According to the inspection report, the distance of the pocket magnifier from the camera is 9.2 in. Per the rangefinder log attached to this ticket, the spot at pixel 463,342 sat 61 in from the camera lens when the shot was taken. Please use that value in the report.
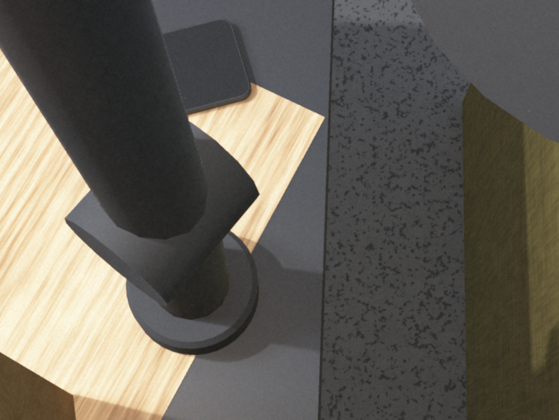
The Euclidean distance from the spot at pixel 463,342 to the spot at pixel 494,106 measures 15.8 in.
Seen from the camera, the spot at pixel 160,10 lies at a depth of 34.6 in.
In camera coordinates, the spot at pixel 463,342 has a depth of 61 in.
